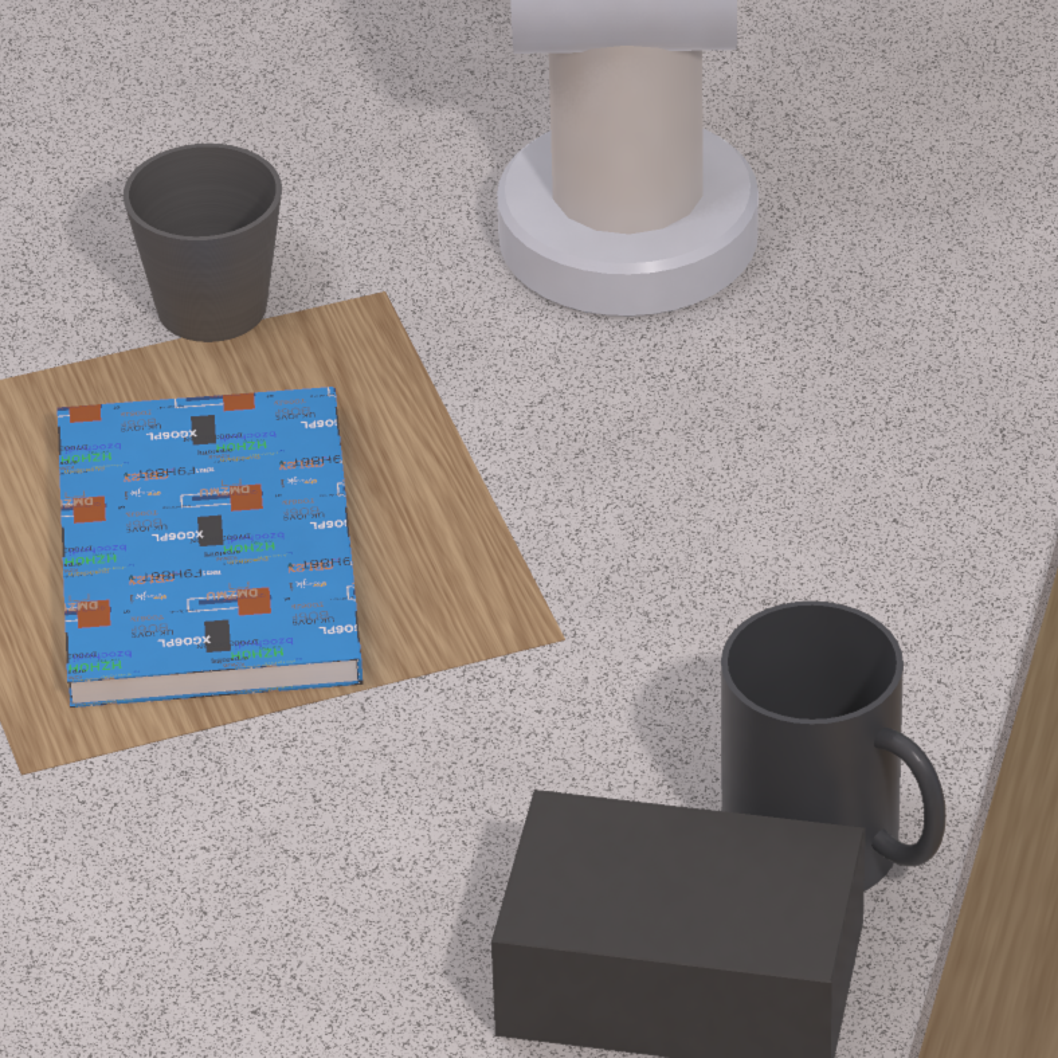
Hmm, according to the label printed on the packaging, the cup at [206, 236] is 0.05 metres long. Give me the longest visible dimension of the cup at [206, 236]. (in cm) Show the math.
Actual size = 5.0 cm (your figure)
Answer: 5.0 cm
